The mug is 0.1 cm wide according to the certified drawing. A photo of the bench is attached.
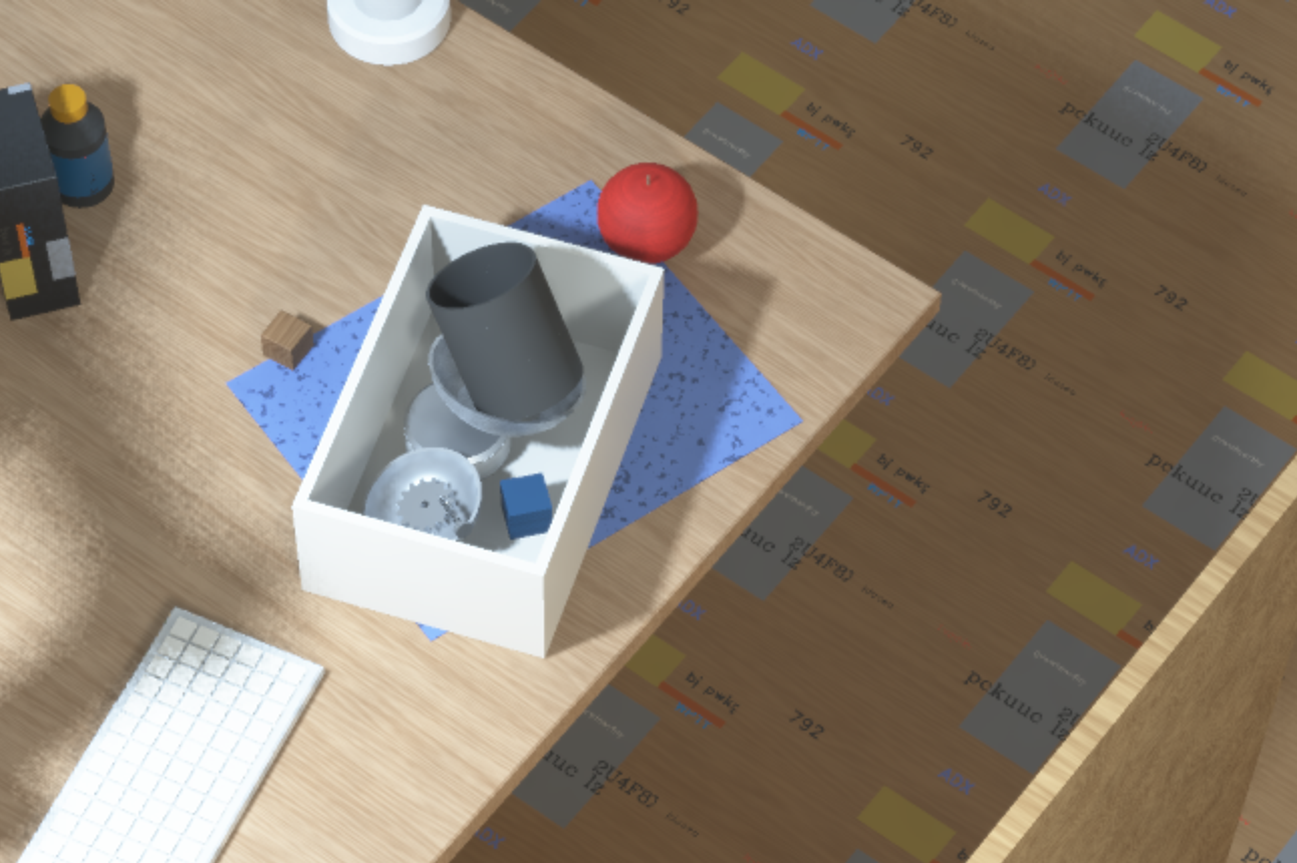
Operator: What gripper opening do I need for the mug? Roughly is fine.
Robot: I think there's been a mix-up: it looks like 0.1 meters, not 0.1 cm.
